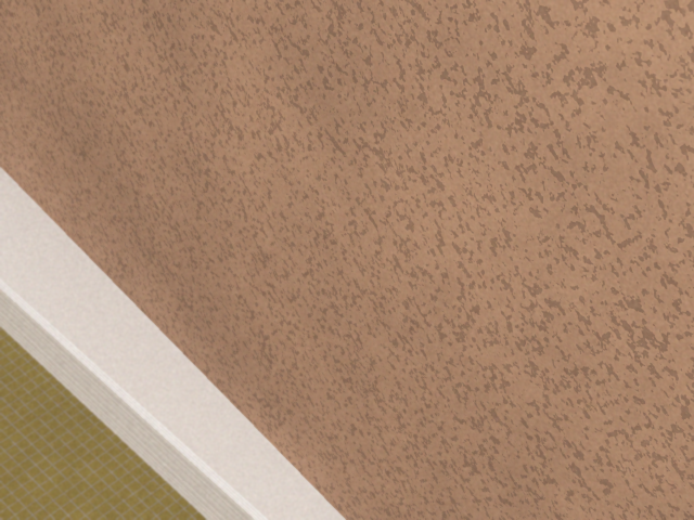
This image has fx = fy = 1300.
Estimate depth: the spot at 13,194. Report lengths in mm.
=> 483 millimetres
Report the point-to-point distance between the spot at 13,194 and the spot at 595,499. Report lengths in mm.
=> 290 millimetres
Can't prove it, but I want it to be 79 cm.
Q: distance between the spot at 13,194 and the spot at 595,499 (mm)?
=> 290 millimetres
